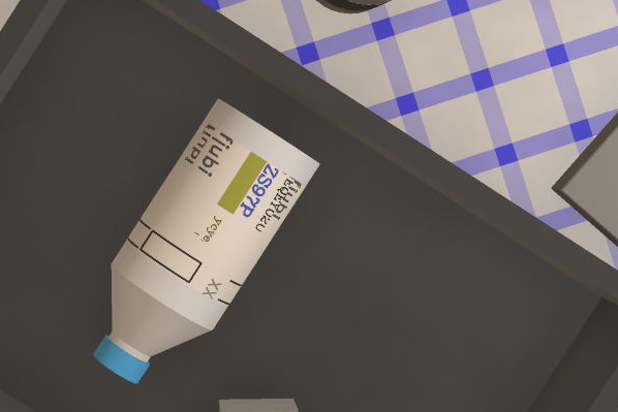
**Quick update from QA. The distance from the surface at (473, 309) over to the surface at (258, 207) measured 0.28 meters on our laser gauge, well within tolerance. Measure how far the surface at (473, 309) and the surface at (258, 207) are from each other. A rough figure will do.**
0.28 meters

